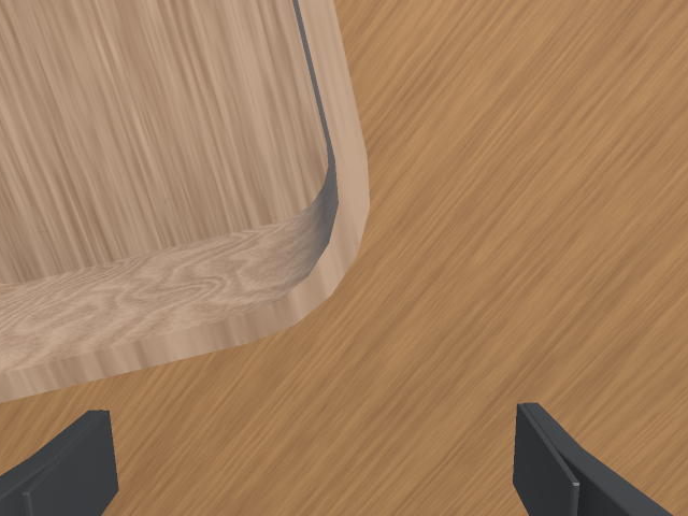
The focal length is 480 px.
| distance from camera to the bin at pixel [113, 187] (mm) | 157 |
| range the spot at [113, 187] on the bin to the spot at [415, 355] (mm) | 119 |
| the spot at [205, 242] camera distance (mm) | 156 |
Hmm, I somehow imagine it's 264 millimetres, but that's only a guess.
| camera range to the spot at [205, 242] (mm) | 156 |
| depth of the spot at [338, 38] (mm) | 69 |
